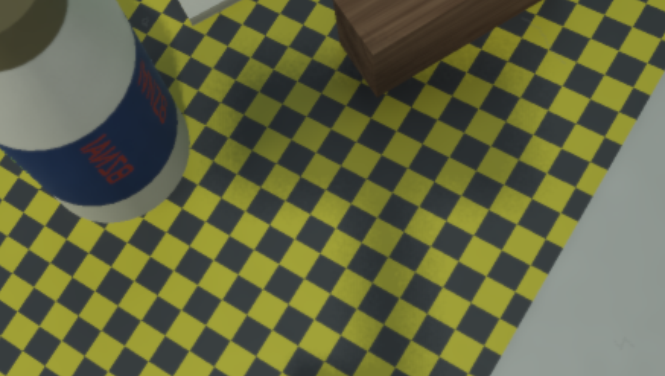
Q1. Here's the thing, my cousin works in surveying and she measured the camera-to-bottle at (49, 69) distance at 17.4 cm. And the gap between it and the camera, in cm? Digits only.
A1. 17.4

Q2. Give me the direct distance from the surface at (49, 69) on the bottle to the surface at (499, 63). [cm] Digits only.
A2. 11.7

